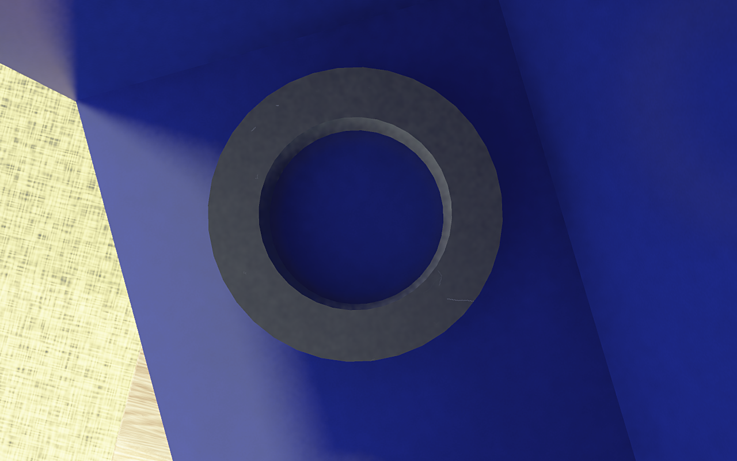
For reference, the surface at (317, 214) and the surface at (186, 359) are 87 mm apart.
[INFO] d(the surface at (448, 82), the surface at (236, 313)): 141 mm
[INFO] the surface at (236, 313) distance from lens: 245 mm
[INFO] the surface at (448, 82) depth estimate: 248 mm
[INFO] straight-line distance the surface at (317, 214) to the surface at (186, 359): 87 mm
